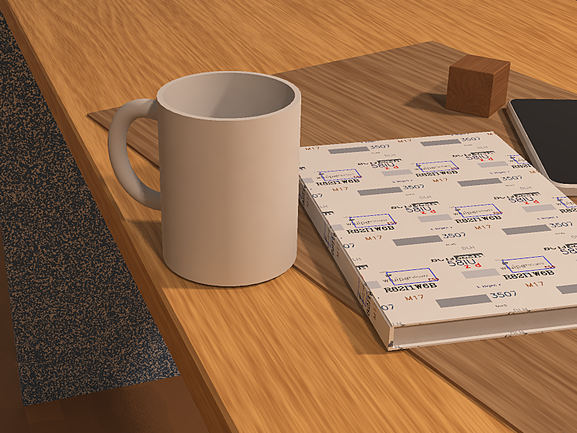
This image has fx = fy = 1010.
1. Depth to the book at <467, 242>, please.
About 52.2 cm
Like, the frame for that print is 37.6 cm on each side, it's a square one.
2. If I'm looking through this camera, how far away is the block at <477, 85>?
About 71.1 cm
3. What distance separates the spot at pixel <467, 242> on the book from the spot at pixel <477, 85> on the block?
About 22 cm
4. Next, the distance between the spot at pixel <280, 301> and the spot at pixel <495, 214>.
About 13.5 cm
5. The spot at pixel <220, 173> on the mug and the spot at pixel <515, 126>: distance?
About 29 cm
